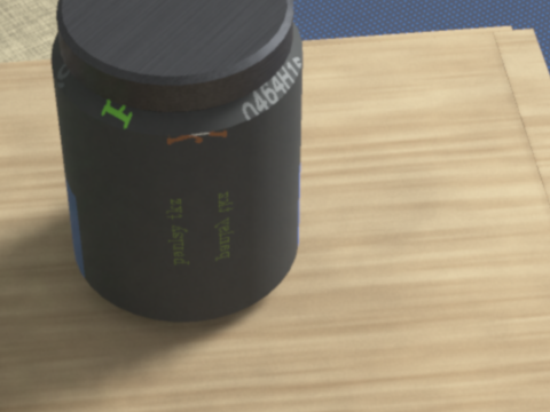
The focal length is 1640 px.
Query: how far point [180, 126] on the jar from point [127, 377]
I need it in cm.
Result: 10.2 cm.
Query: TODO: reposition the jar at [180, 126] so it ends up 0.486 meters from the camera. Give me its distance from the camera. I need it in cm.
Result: 51.6 cm.
